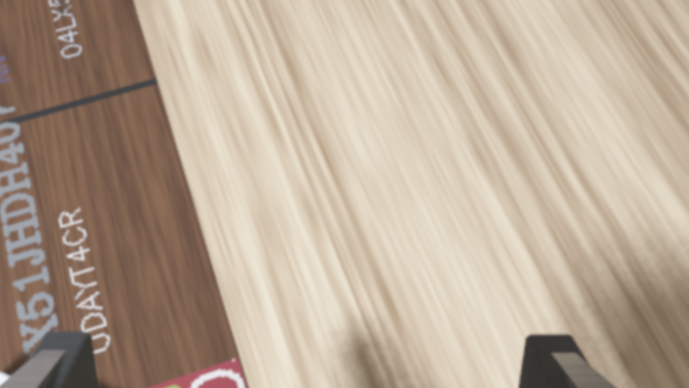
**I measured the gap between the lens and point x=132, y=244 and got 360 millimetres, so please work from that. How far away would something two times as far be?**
720 millimetres

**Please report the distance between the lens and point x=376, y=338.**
346 millimetres

